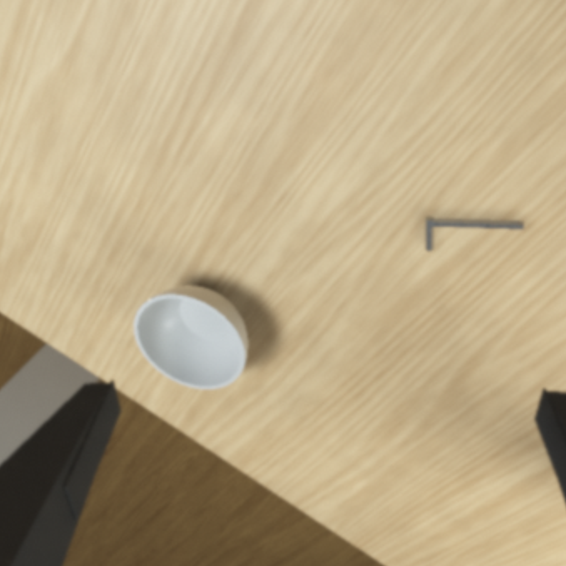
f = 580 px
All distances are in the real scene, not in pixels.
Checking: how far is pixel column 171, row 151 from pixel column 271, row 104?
0.093 m

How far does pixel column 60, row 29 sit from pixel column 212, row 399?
0.357 m

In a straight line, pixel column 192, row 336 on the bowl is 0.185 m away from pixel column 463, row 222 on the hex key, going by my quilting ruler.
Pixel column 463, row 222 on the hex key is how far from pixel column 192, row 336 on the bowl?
0.185 m

